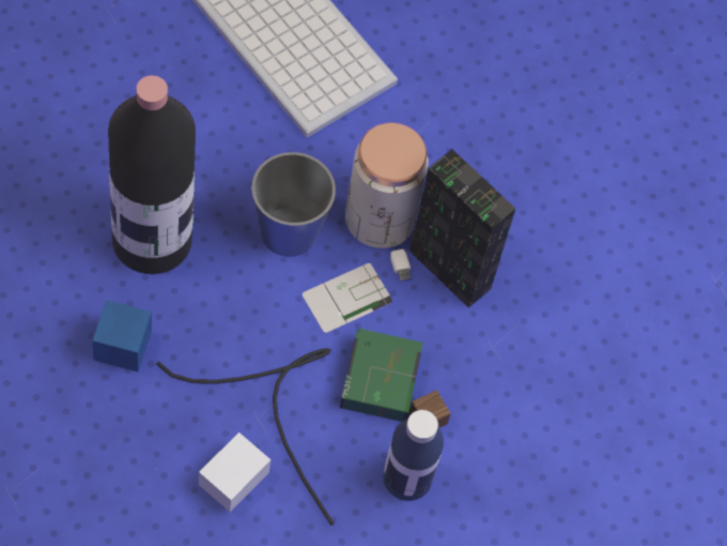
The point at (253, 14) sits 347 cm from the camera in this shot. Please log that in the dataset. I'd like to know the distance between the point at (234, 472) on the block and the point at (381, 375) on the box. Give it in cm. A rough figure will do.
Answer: 27
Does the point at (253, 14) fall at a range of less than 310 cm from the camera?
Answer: no
